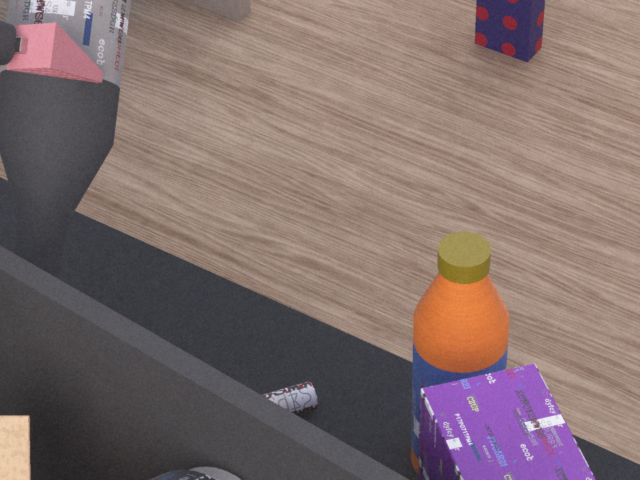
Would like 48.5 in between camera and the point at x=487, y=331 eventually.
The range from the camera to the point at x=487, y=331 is 41.2 in.
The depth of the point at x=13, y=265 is 38 in.
